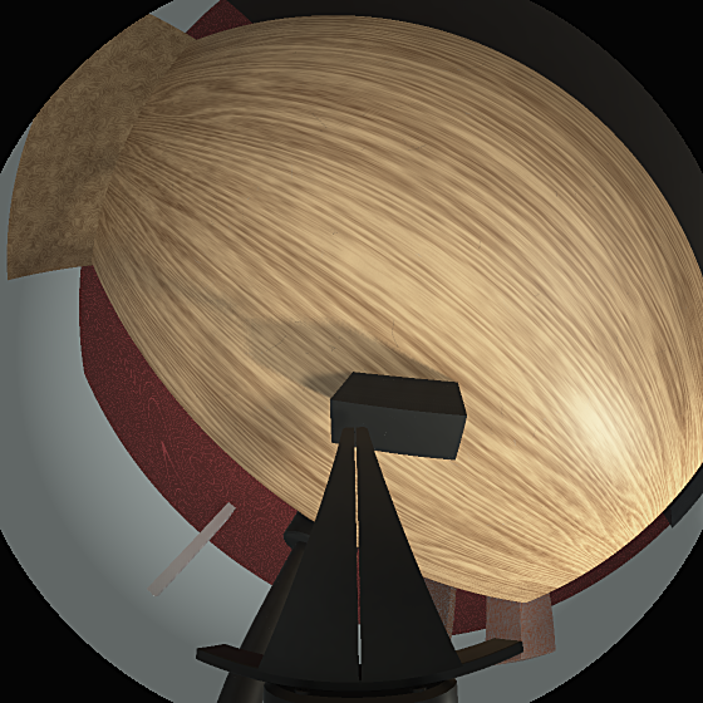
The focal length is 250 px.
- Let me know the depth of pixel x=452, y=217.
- 5.9 inches
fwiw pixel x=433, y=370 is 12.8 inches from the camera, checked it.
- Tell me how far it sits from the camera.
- 12.8 inches
